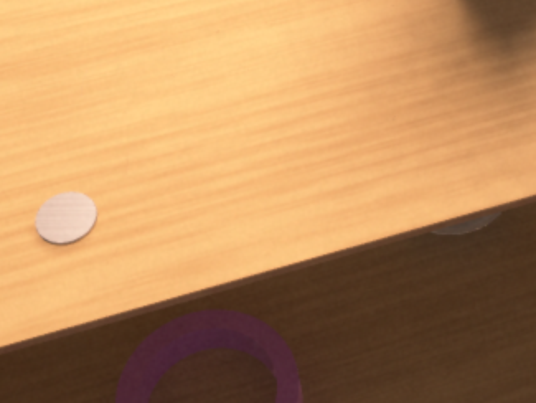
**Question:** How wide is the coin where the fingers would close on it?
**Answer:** 2.4 centimeters

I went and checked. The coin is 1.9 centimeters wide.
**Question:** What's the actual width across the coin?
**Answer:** 1.9 centimeters

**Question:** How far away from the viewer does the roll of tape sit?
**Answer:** 54.5 centimeters

